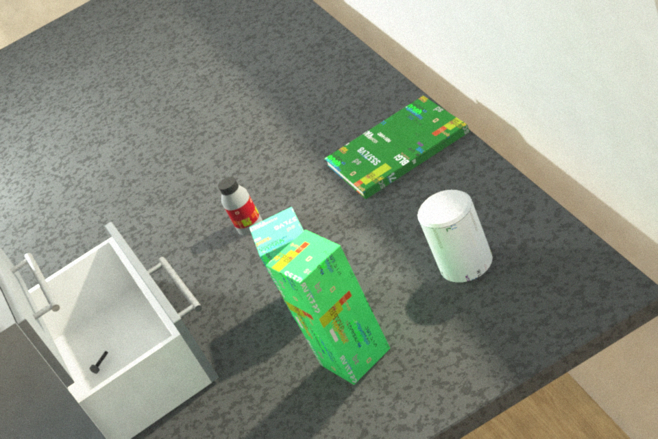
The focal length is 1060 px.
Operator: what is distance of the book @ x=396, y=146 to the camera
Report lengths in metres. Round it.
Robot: Roughly 1.7 m.
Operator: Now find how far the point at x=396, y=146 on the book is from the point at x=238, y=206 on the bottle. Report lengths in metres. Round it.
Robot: It's about 0.3 m.
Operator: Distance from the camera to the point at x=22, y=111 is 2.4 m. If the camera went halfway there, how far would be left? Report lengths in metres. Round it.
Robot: That comes to 1.2 m.
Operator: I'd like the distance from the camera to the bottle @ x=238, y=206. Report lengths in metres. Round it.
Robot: The camera is 1.7 m from the bottle @ x=238, y=206.
